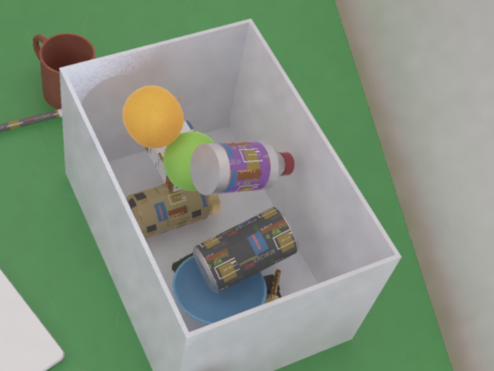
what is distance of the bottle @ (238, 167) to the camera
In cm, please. 100.8
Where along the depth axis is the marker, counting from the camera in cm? 124.4
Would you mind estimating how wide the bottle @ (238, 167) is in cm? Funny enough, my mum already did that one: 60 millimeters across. 6
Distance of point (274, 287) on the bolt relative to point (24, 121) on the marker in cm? 44
